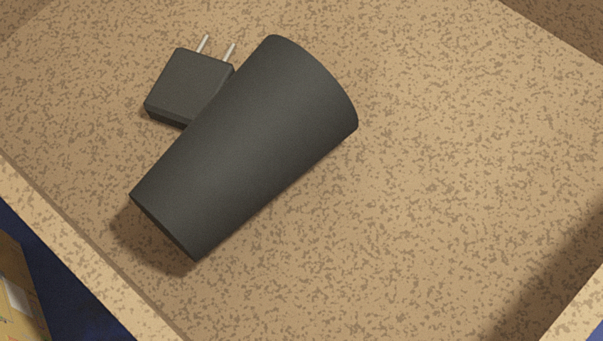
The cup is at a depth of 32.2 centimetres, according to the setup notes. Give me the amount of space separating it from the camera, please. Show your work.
Depth ≈ 32.2 cm (your figure)
So the depth is 32.2 cm.
